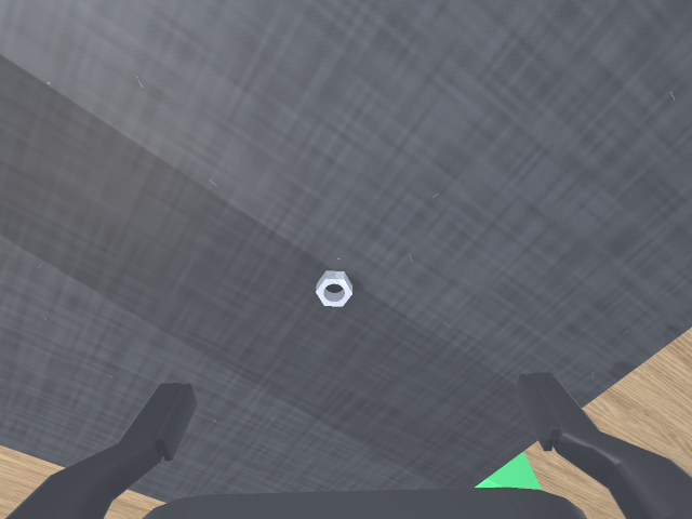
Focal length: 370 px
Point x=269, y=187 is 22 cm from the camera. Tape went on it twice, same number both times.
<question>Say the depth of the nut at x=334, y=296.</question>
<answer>The camera sees the nut at x=334, y=296 at a depth of 24.9 cm.</answer>
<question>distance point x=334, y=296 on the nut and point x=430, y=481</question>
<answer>The 3D distance between point x=334, y=296 on the nut and point x=430, y=481 comes to 22.5 cm.</answer>
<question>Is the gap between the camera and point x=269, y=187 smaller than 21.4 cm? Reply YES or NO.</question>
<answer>NO</answer>
